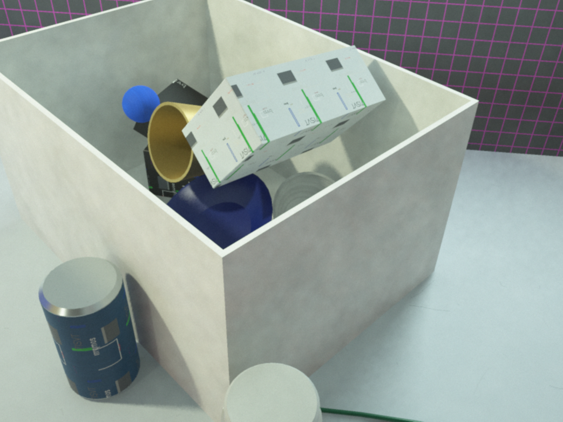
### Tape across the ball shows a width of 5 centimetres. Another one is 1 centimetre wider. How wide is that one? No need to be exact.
6 centimetres

